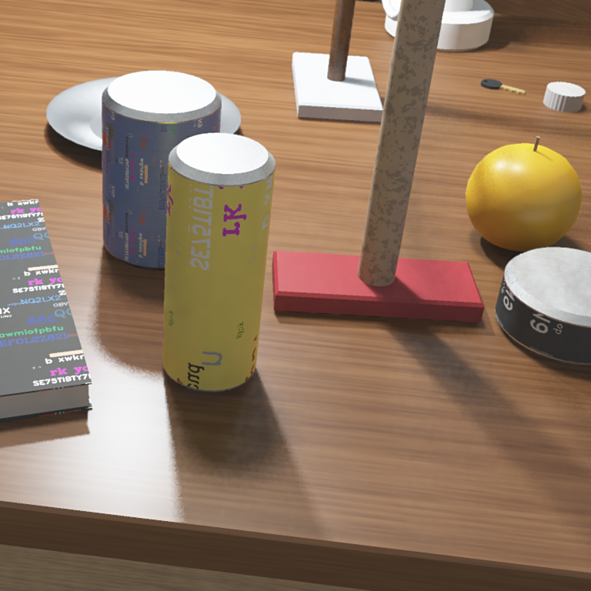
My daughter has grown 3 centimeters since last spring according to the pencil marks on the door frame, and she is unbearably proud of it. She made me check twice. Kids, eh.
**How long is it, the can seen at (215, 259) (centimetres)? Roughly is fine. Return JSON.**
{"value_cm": 14}

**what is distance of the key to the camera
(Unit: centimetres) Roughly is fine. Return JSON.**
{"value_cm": 94}

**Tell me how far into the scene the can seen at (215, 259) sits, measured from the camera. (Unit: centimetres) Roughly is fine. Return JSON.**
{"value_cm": 49}

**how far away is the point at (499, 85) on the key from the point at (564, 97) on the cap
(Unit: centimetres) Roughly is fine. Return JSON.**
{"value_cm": 7}

